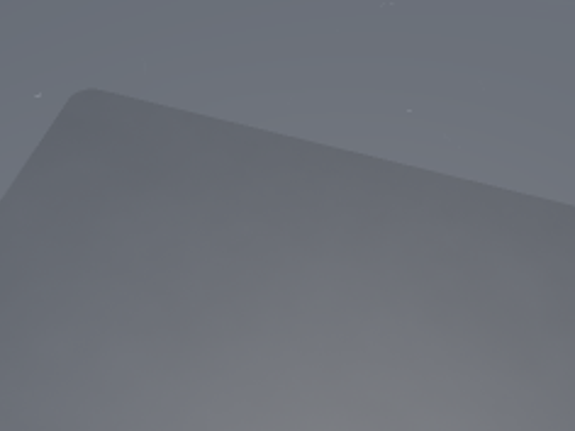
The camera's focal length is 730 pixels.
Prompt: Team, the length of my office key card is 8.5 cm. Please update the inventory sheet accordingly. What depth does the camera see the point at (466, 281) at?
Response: 37.8 cm from the camera.

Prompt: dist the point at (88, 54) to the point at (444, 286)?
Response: 25.6 cm or so.

